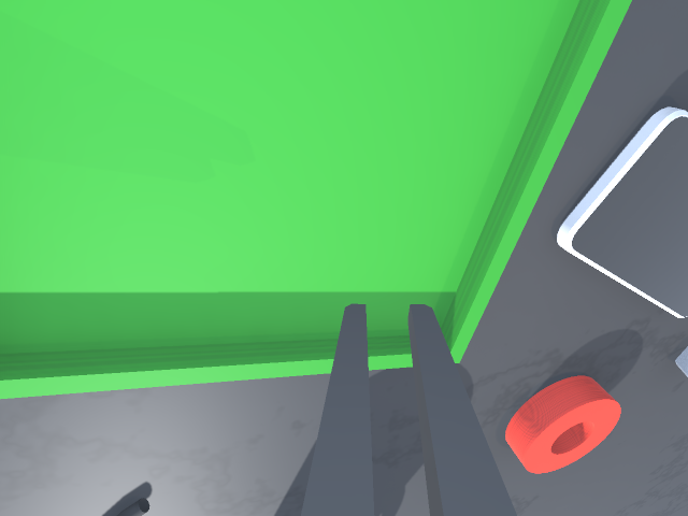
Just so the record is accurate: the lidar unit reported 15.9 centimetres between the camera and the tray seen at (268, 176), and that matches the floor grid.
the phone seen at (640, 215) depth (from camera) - 22.9 centimetres.
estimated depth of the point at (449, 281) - 22 centimetres.
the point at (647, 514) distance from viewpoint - 61.4 centimetres.
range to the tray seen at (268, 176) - 15.9 centimetres.
